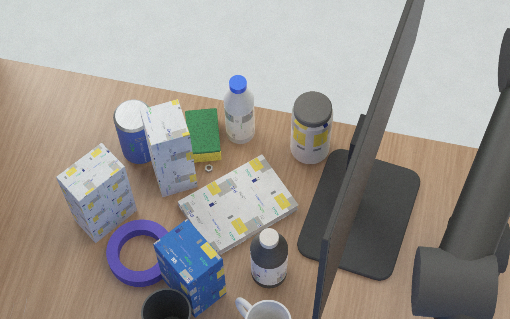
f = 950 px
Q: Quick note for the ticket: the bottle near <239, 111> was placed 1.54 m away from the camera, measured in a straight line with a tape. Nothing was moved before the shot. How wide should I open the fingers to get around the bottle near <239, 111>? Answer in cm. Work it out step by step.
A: Depth ≈ 154.0 cm (as stated)
Endpoints: (224, 109), (253, 109)
Apparent size = 253 − 224 = 29 px
Actual size = depth × apparent size / focal length = 154.0 × 29 / 950 = 4.7 cm
